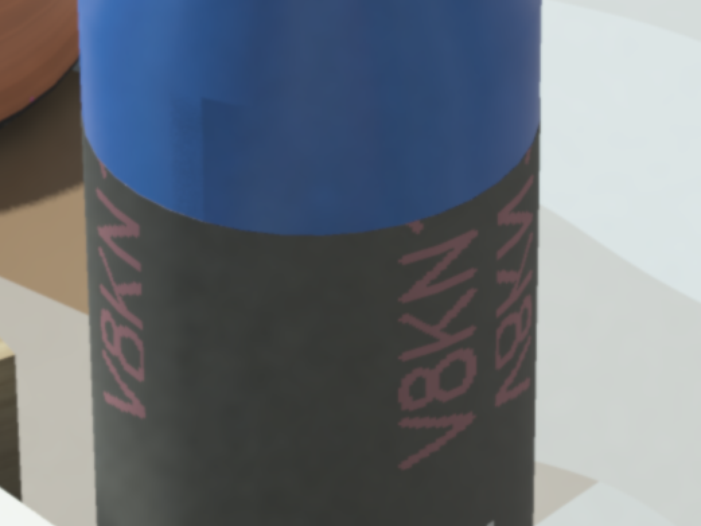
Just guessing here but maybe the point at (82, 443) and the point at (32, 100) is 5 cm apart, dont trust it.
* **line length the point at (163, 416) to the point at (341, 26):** 6 cm
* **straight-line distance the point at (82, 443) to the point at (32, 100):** 7 cm
